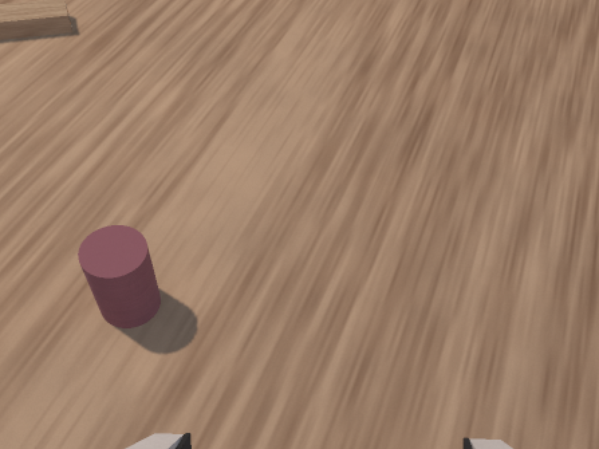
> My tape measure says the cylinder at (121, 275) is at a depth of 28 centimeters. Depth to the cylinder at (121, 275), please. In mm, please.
The cylinder at (121, 275) is at a depth of 280 mm.
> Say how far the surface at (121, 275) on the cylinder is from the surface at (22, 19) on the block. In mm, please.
The surface at (121, 275) on the cylinder and the surface at (22, 19) on the block are 282 mm apart.
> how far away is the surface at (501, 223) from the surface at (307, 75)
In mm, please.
The vector from the surface at (307, 75) to the surface at (501, 223) has a length of 196 mm.
